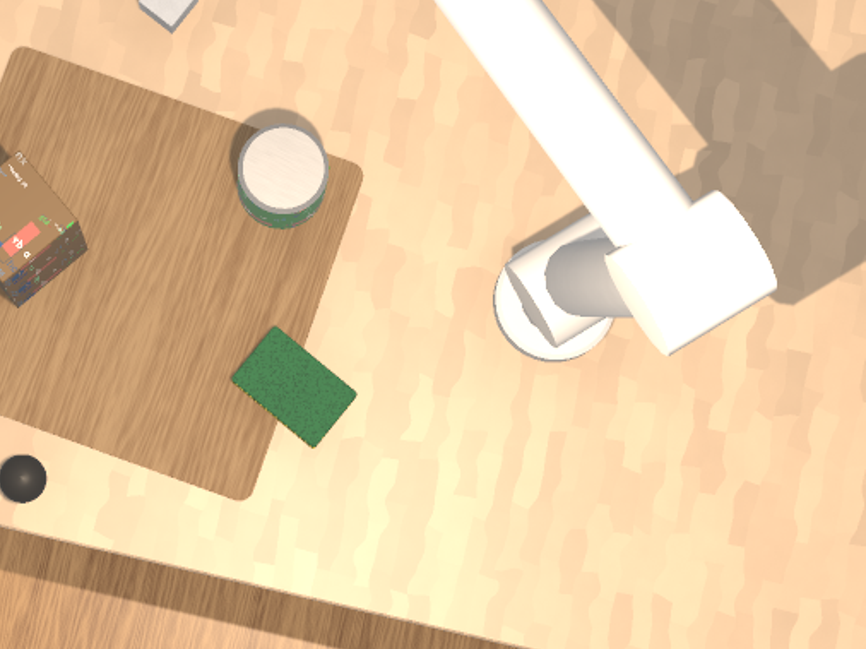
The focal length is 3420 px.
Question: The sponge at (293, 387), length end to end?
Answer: 0.09 m

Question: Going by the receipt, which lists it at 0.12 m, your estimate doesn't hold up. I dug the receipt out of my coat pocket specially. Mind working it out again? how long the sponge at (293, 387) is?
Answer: 0.12 m

